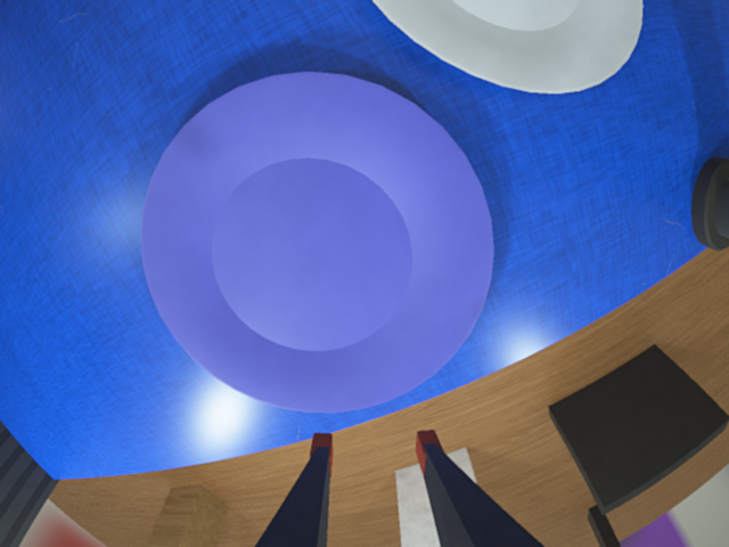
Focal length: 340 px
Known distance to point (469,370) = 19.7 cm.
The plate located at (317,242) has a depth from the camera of 16.4 cm.
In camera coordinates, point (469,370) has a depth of 19.7 cm.
